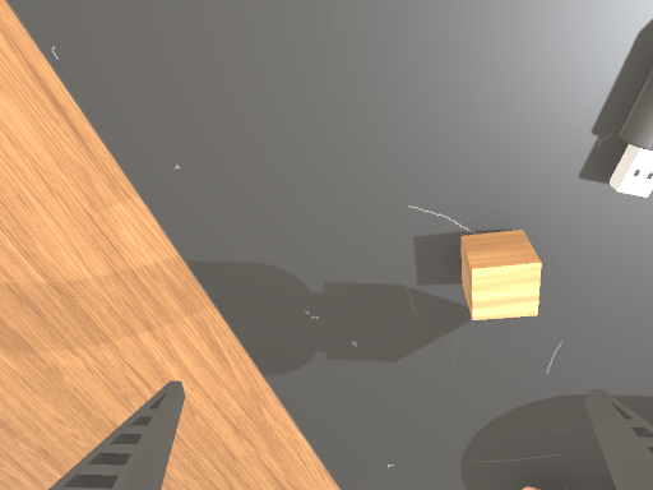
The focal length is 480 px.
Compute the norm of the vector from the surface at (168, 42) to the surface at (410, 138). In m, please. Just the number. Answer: 0.07
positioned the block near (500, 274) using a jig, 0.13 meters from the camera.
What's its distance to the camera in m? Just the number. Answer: 0.13
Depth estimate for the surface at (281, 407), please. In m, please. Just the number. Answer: 1.5
